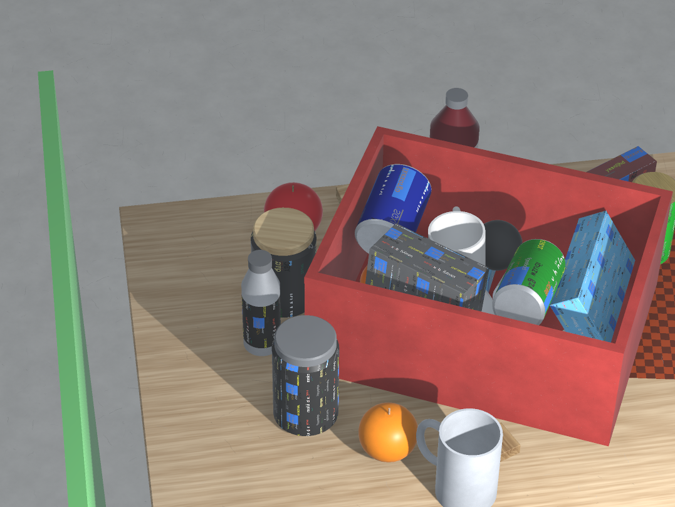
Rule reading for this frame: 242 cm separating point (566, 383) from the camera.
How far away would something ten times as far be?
2420 cm
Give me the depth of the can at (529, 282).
about 241 cm
